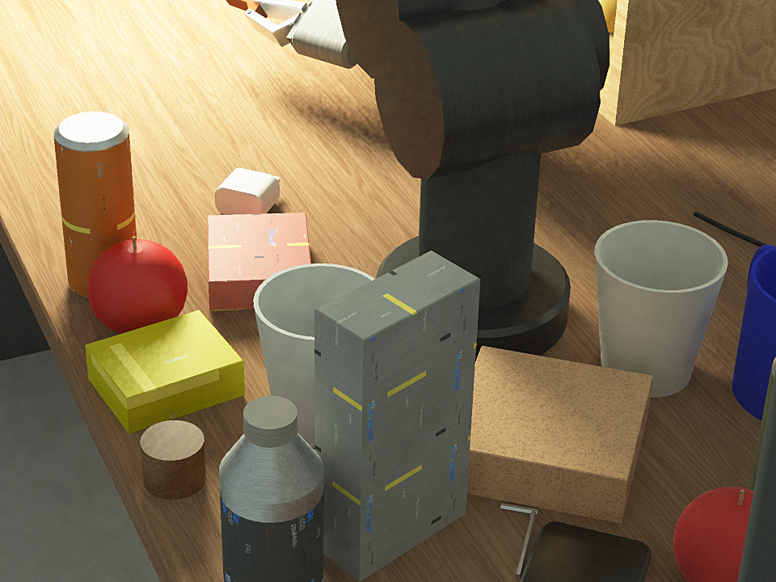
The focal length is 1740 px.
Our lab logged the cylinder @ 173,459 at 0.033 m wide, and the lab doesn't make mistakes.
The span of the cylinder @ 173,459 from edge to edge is 0.033 m.
